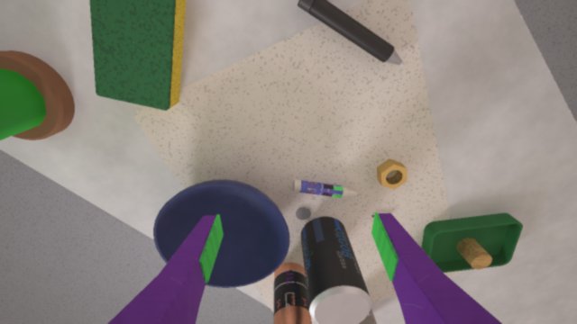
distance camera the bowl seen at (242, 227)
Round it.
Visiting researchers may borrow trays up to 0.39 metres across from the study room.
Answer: 0.36 metres or so.
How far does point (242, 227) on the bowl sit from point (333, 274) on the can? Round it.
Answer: The distance is about 0.15 metres.
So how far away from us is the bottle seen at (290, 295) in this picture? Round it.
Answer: Roughly 0.35 metres from the viewpoint.
